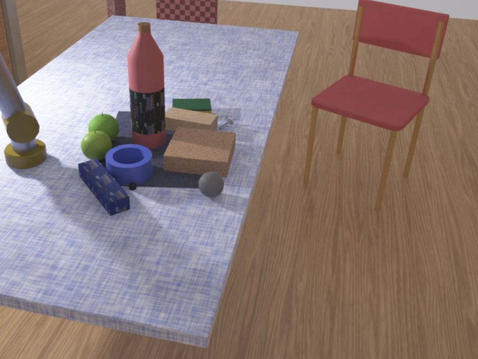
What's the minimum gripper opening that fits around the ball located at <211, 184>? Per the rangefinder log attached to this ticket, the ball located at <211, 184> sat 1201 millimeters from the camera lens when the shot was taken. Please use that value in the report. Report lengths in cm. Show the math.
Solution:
Distance from the camera: about 120.1 cm (given)
Edges: (198, 184), (223, 184)
Size in pixels = 223 - 198 = 25 px
Focal length: about 550 px
Actual size = distance from the camera * size in pixels / focal length = 120.1 * 25 / 550 = 5.5 cm
